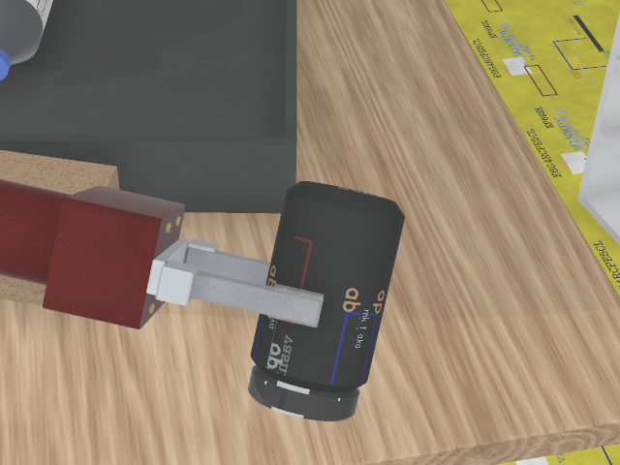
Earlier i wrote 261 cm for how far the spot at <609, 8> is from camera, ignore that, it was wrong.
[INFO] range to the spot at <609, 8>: 277 cm
